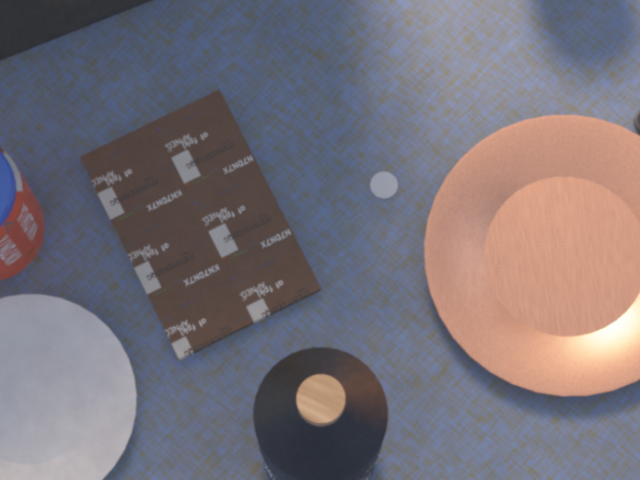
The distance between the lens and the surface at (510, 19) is 1.6 m.
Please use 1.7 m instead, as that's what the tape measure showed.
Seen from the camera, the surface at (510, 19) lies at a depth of 1.7 m.
